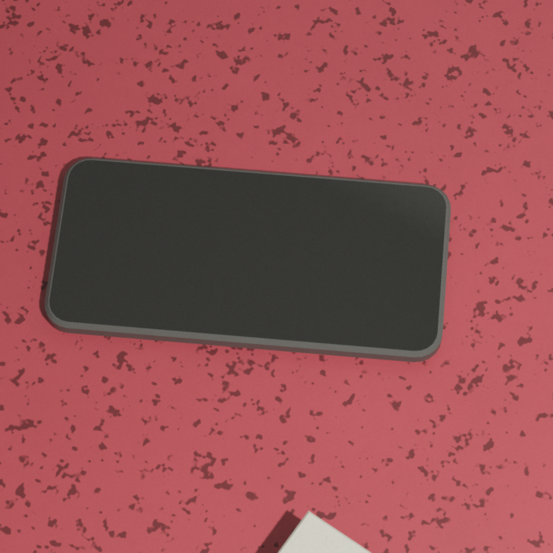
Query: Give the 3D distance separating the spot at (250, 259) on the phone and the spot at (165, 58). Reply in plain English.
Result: 103 mm
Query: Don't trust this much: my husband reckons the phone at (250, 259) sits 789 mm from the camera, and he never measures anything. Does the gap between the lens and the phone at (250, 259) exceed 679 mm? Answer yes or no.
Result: yes
